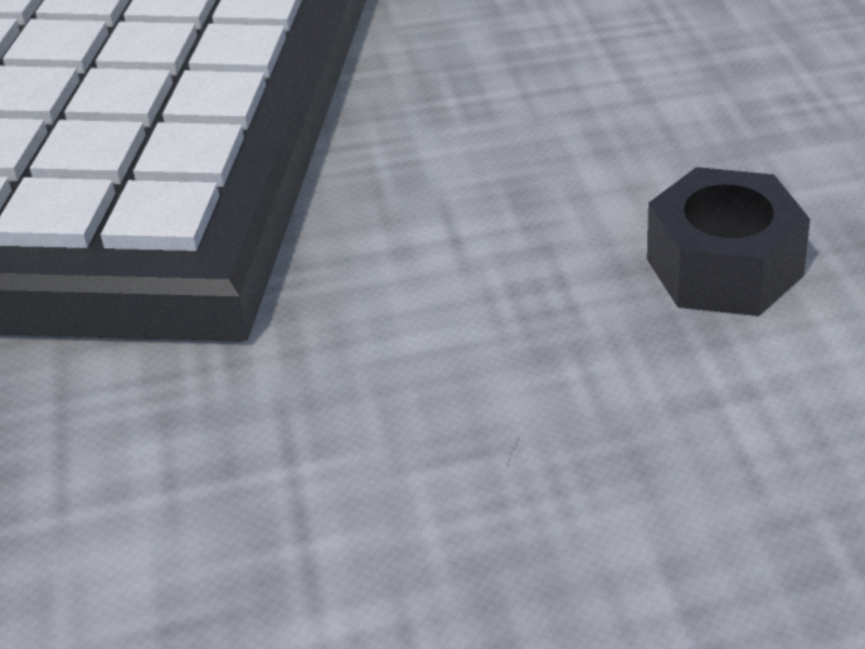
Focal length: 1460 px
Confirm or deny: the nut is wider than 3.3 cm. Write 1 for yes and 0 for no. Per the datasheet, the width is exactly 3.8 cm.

1

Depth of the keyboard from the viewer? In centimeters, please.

41.6

